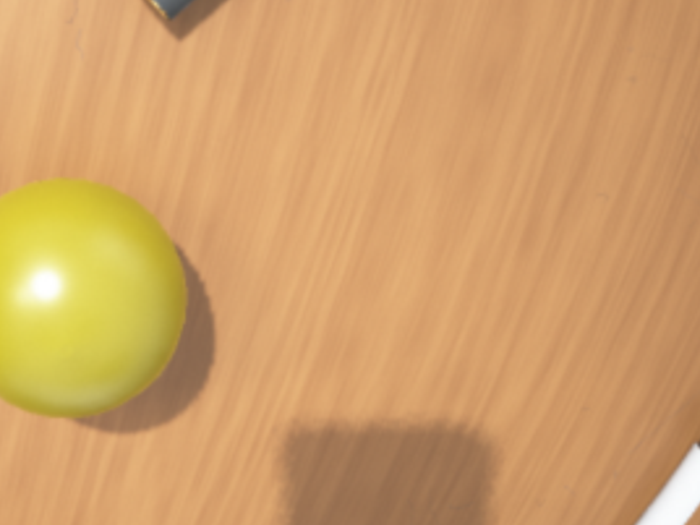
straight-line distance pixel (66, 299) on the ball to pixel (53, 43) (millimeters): 72
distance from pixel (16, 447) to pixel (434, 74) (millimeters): 160
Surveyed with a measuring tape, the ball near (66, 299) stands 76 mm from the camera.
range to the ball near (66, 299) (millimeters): 76
